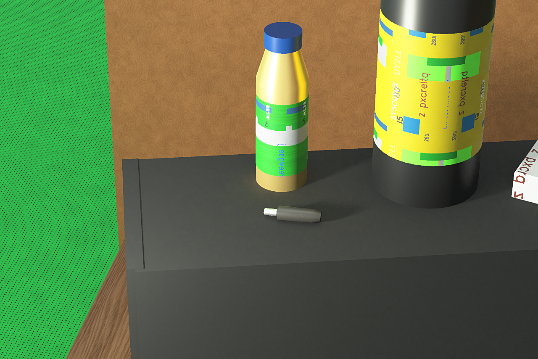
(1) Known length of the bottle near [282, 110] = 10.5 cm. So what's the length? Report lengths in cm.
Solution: 10.5 cm
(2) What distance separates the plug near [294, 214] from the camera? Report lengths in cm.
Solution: About 82.9 cm
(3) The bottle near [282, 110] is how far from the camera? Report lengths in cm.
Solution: About 83.2 cm
